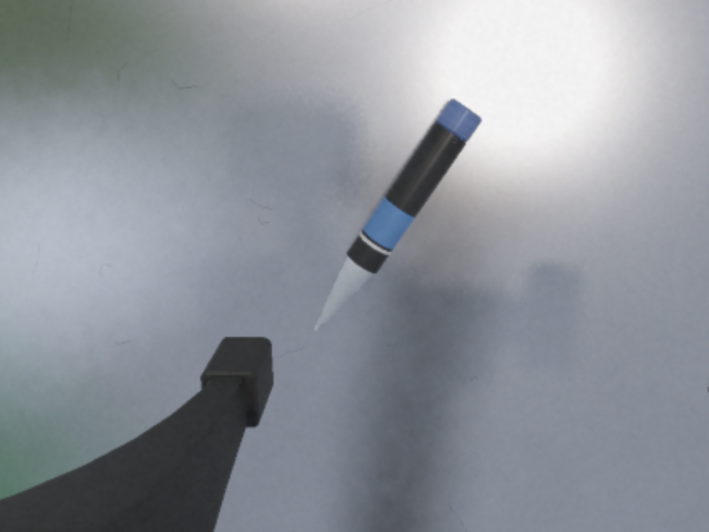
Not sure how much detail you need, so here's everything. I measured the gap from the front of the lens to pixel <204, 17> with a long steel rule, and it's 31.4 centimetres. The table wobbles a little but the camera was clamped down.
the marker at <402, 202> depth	30.6 centimetres
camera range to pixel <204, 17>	31.4 centimetres
